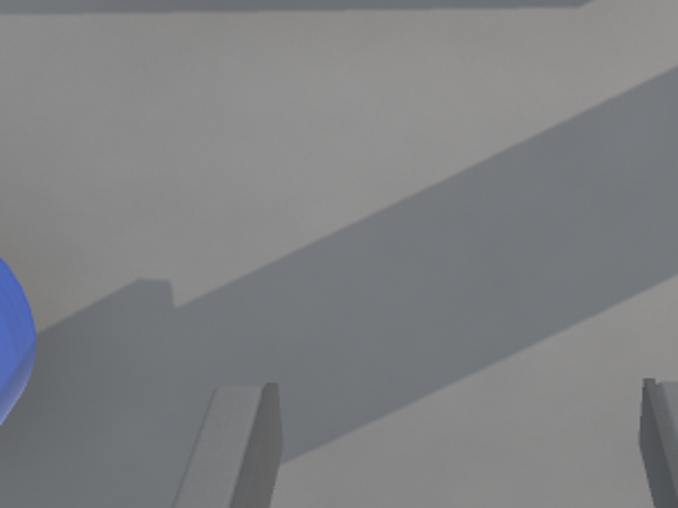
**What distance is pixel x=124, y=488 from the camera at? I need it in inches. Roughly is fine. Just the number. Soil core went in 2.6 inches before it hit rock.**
14

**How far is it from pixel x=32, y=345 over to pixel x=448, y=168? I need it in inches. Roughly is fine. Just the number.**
5

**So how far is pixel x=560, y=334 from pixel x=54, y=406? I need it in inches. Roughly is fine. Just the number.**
6

